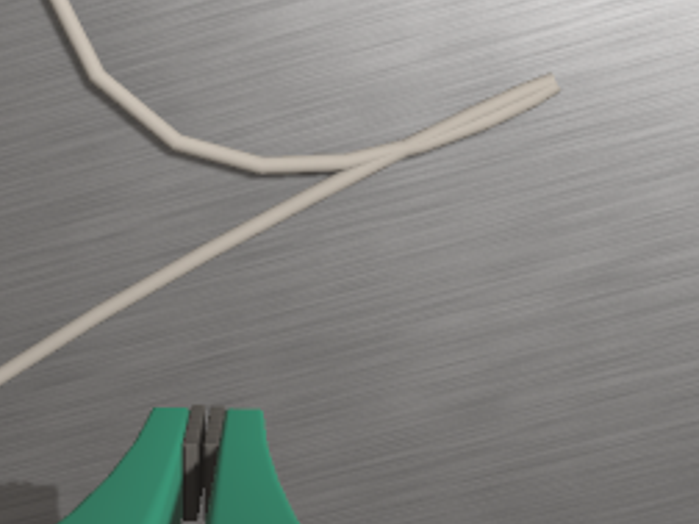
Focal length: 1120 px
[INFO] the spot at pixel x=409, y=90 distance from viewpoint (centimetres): 23
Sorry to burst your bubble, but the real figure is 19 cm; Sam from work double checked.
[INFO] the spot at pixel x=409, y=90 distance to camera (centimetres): 19
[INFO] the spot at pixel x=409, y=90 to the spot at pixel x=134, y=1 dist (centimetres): 5
